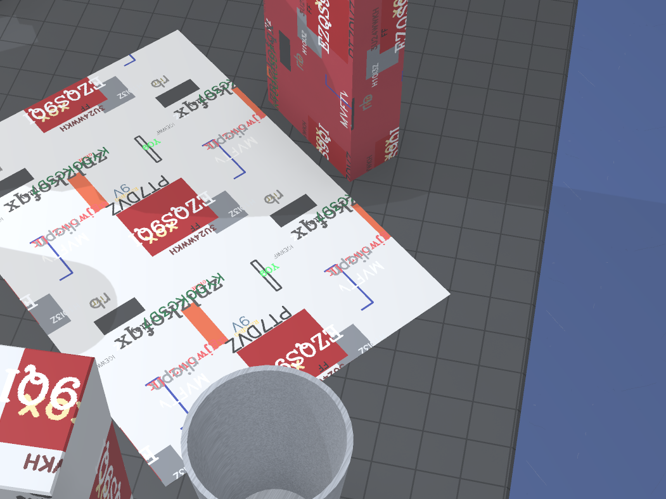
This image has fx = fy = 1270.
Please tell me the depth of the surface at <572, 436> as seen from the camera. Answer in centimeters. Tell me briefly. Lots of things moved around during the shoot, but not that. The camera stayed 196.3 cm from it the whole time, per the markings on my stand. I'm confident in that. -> You said it's 196.3 cm.
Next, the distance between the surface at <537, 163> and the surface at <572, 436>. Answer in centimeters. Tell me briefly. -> 100.8 cm
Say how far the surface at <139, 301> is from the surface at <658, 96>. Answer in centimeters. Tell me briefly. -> It comes to 165.7 cm.
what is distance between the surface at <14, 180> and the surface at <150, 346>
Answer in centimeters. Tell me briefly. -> I get 20.1 cm.
